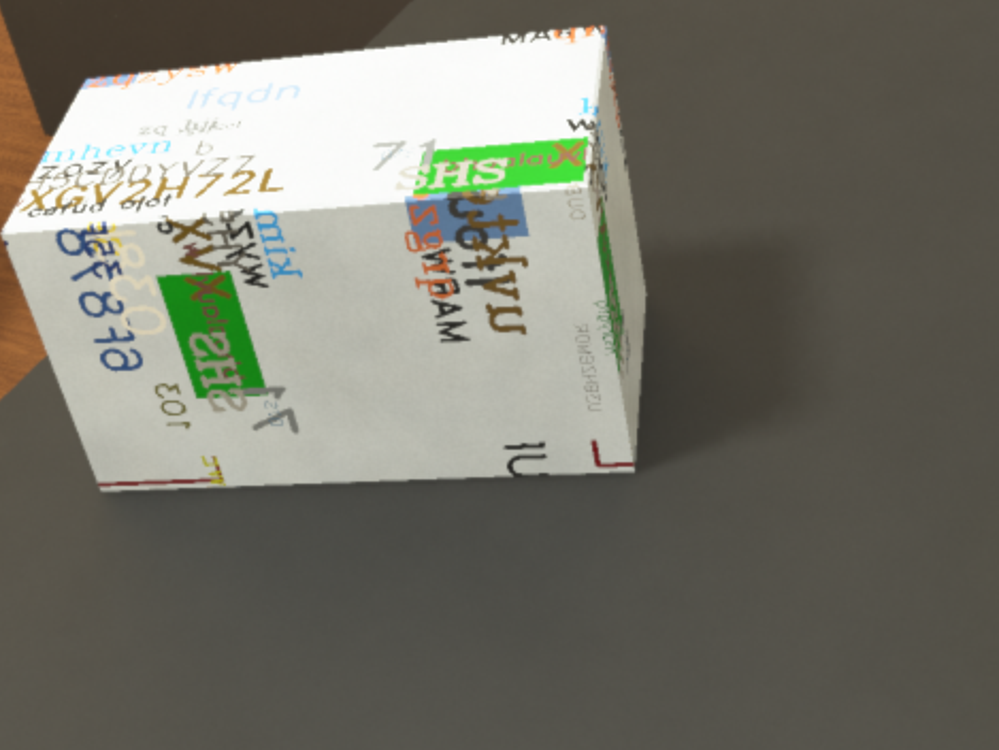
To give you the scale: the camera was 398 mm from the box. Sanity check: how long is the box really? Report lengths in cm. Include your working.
Depth: about 39.8 cm (as stated)
Edges: (29, 309), (638, 246)
Span in the image = sqrt((638 - 29)^2 + (309 - 246)^2) = 612 px
Focal length: about 1810 px
Physical span = depth * span in the image / focal length = 39.8 * 612 / 1810 = 13.5 cm
